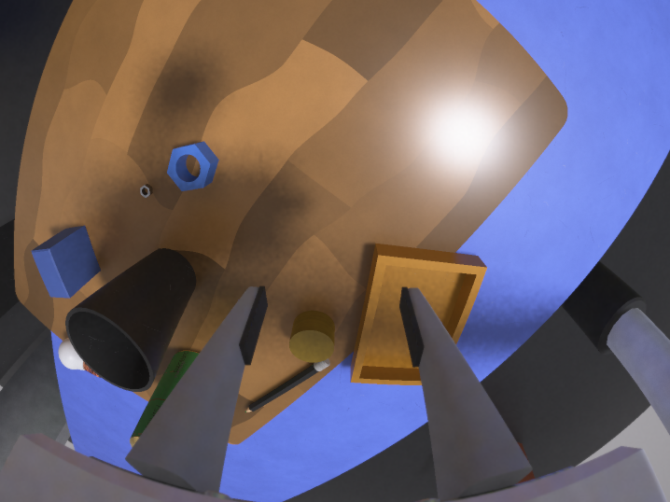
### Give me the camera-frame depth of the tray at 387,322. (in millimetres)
Maybe 271 mm.

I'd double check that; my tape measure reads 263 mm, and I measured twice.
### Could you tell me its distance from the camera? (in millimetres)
It's 263 mm away.

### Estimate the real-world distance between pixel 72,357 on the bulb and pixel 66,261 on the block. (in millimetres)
It comes to 163 mm.

